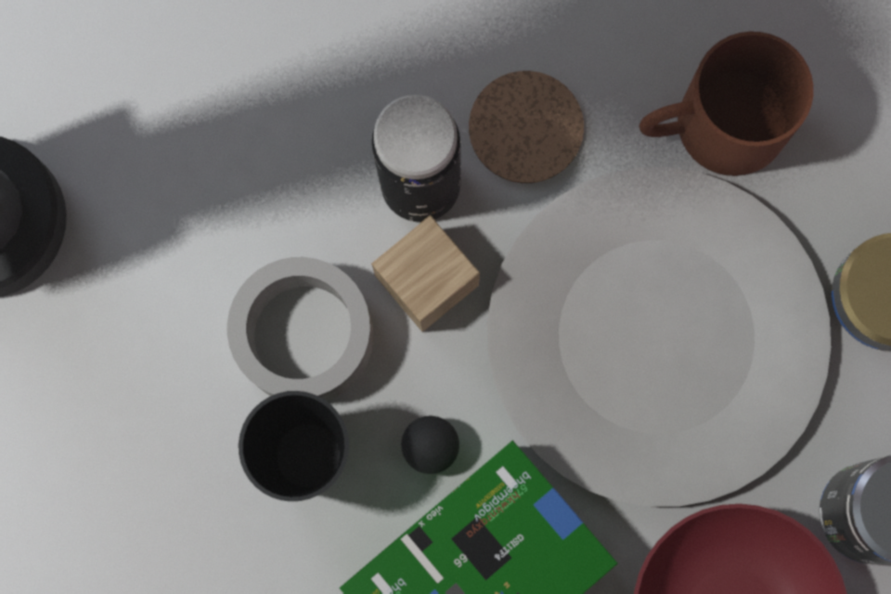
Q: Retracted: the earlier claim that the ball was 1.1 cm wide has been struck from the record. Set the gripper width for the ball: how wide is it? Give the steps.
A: Distance ≈ 114.3 cm
Endpoints: (401, 445), (458, 445)
Span in the image = 458 − 401 = 57 px
Focal length ≈ 1580 px
Actual span = distance × span in the image / focal length = 114.3 × 57 / 1580 = 4.1 cm
